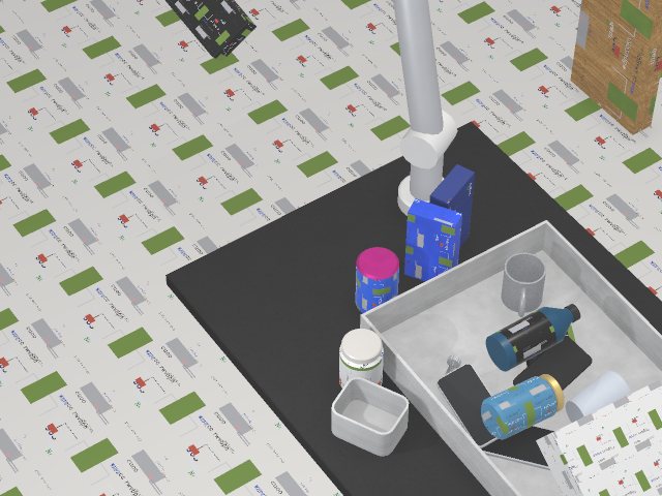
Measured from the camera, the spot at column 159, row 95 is 4.53 meters away.
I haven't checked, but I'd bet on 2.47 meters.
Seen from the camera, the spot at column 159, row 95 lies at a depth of 4.53 meters.
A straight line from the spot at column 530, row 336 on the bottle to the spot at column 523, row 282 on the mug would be 0.22 meters long.
